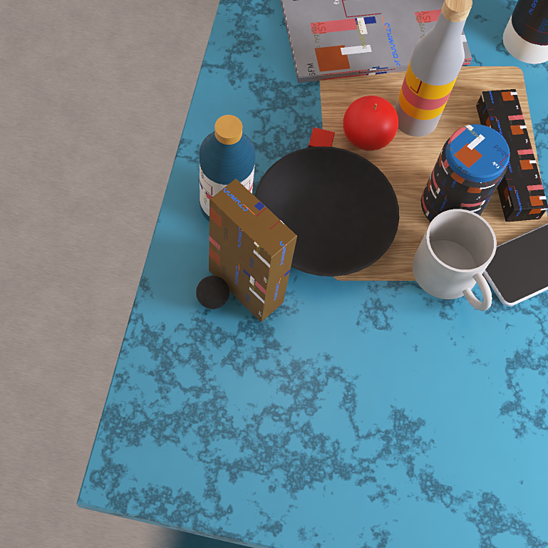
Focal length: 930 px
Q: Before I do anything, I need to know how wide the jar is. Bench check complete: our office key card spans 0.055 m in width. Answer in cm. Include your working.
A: Distance from the camera: about 107.2 cm
Edges: (436, 162), (494, 191)
Span in pixels = sqrt((494 - 436)^2 + (191 - 162)^2) = 65 px
Actual span = distance from the camera * span in pixels / focal length = 107.2 * 65 / 930 = 7.5 cm
